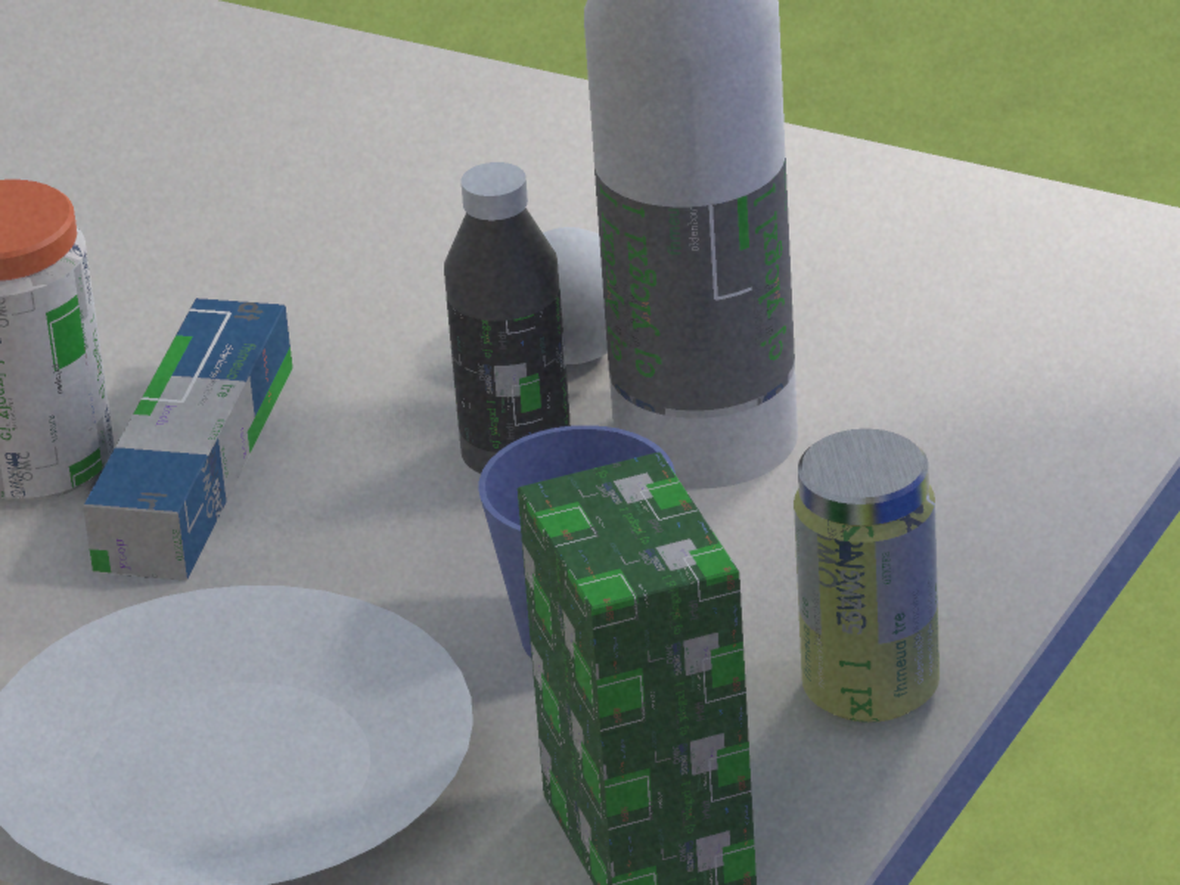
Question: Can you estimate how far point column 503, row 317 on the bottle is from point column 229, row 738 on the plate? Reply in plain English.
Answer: Just about 25 cm.

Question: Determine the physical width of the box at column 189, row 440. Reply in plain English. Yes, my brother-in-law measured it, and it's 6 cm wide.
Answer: That's given as 6 cm.

